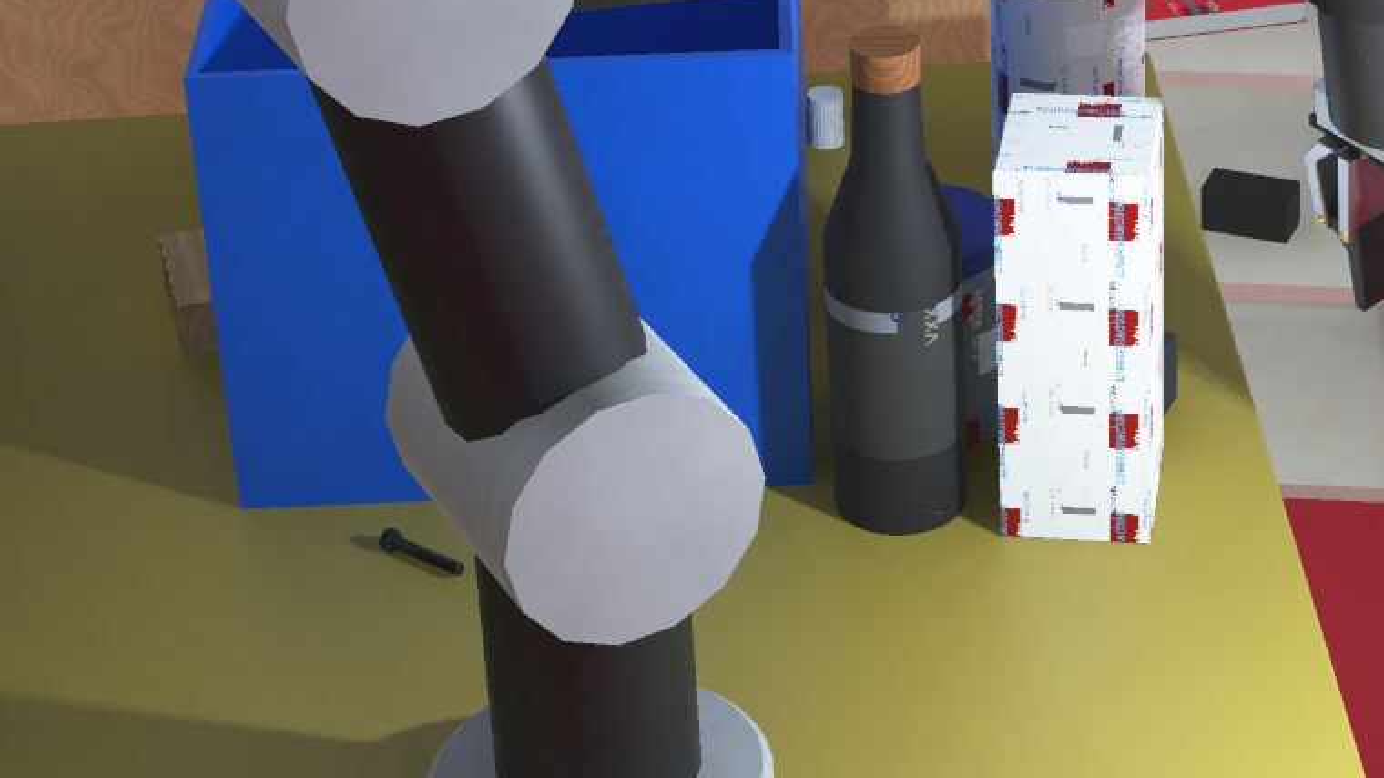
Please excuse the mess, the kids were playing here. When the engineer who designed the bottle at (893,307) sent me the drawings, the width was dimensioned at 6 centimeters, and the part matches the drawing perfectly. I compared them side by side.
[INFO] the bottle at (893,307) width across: 6 centimeters
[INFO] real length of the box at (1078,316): 20 centimeters
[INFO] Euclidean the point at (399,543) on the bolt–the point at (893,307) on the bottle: 26 centimeters
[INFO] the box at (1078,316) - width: 7 centimeters
